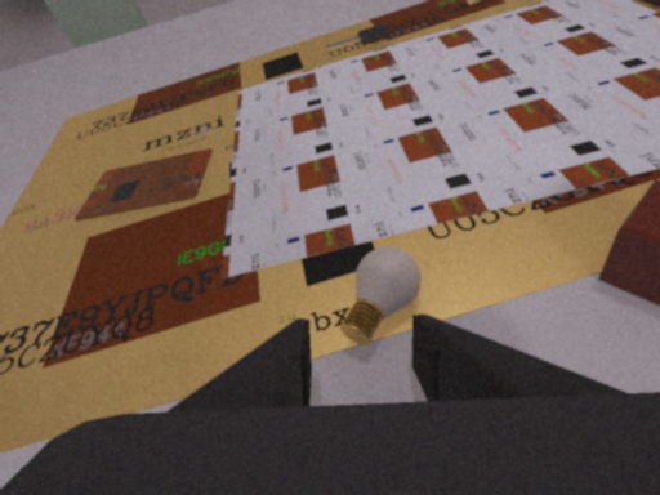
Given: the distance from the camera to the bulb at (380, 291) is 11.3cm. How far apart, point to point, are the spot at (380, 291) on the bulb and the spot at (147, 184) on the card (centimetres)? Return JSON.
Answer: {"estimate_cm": 15.7}
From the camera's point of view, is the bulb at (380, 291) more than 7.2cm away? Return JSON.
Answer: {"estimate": true}
